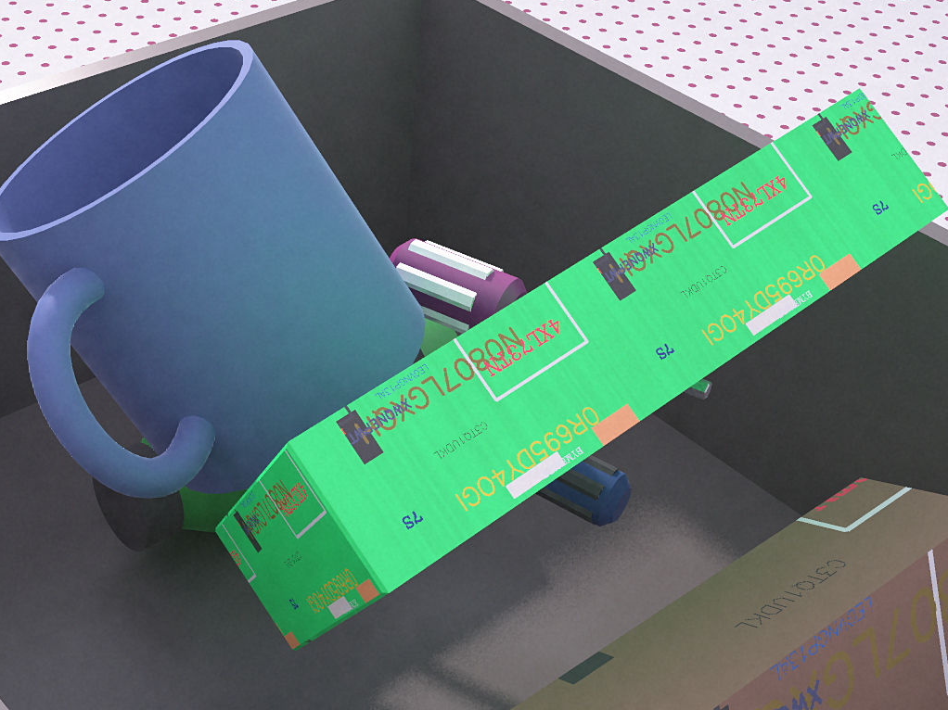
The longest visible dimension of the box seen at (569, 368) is 18.6 centimetres.
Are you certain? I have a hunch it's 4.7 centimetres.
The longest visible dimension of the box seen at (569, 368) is 18.6 centimetres.
